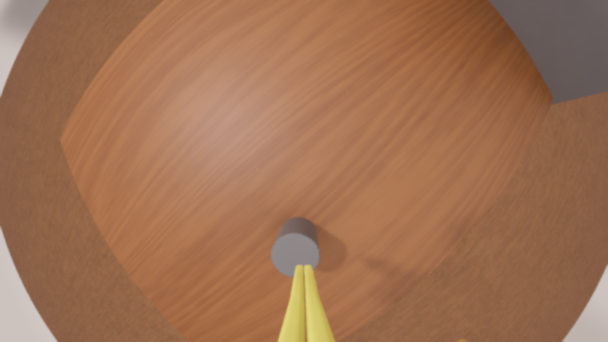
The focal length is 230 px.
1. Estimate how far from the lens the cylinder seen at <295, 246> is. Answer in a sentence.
The camera depth at the cylinder seen at <295, 246> is 212 mm.
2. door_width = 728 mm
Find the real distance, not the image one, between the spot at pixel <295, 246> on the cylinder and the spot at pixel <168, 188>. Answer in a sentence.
Measured in 3D, the distance from the spot at pixel <295, 246> on the cylinder to the spot at pixel <168, 188> is 203 mm.
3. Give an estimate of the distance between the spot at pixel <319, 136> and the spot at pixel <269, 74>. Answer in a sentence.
The 3D distance between the spot at pixel <319, 136> and the spot at pixel <269, 74> comes to 104 mm.
